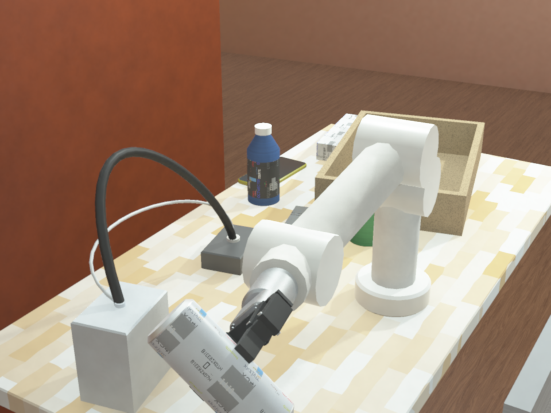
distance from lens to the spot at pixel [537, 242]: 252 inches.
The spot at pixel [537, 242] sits 252 inches from the camera.
